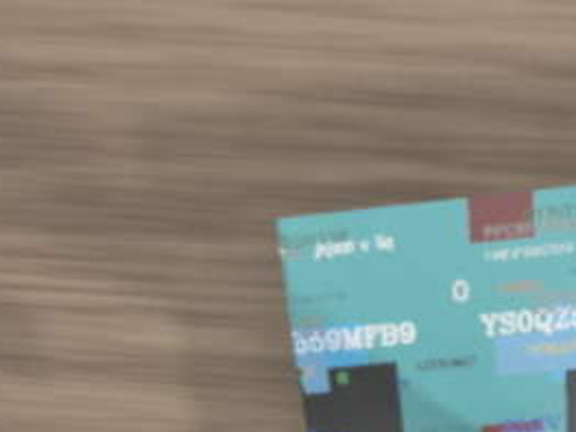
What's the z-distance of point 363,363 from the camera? 9.3cm
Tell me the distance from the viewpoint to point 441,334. 9cm
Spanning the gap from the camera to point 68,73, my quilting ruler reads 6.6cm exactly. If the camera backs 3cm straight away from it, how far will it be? 9.6cm
